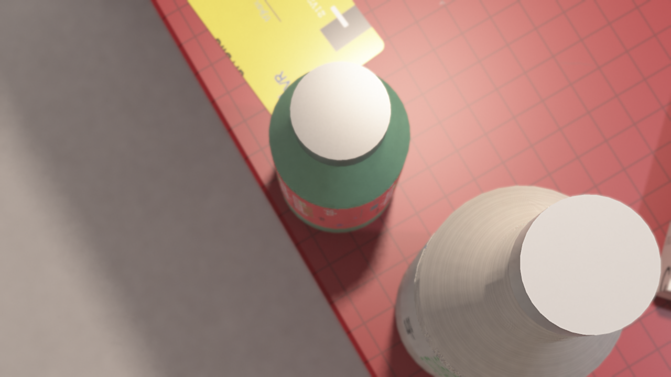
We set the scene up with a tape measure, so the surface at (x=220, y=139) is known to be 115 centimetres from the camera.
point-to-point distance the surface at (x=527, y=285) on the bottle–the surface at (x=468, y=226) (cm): 8
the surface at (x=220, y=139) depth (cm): 115
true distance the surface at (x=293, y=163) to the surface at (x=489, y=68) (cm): 14
